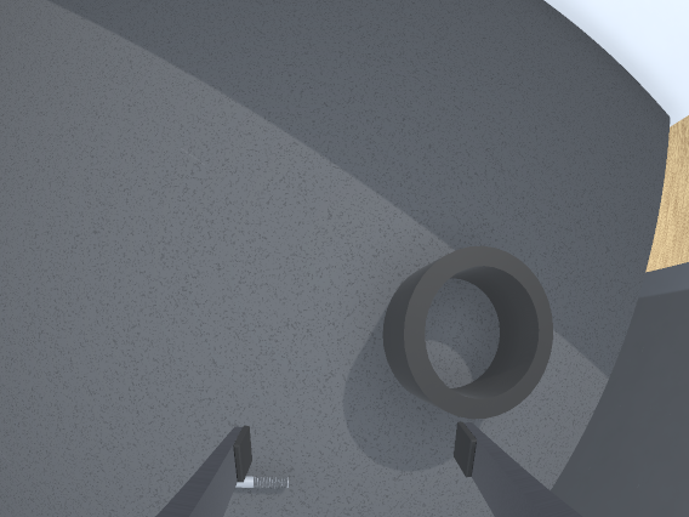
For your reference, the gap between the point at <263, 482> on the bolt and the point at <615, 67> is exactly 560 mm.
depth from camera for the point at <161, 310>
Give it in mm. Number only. 224
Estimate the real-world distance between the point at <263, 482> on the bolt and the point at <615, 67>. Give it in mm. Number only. 560
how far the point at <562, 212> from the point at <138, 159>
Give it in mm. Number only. 338
